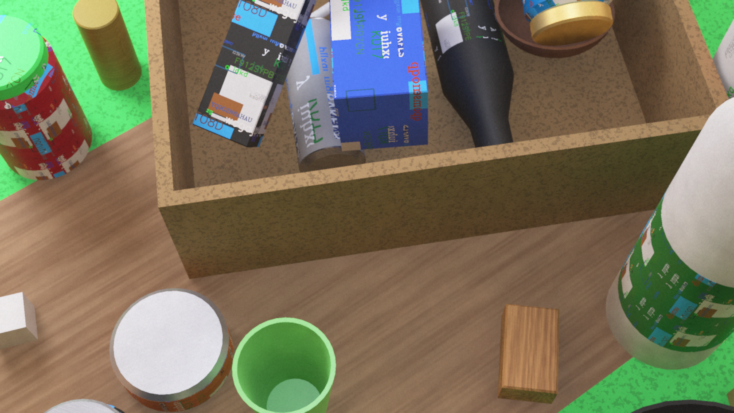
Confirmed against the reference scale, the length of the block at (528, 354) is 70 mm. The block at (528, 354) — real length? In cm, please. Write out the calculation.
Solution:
Physical span ≈ 7.0 cm, as given
Answer: 7.0 cm
